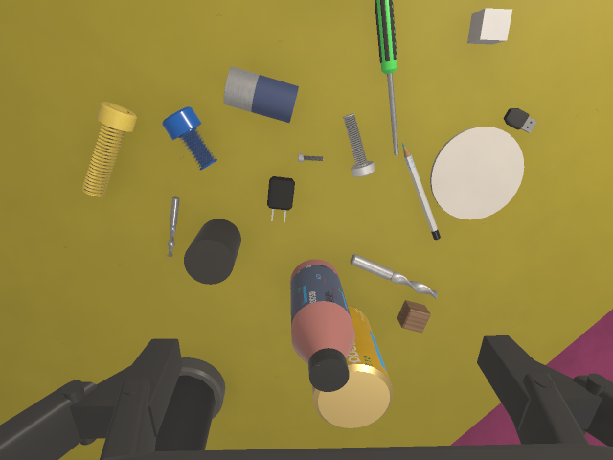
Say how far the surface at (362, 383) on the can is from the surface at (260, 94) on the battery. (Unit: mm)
Approx. 270mm.
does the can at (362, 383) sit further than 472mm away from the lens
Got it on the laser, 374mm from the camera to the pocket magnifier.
No.
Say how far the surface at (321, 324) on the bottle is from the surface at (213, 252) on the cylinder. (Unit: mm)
Approx. 117mm.
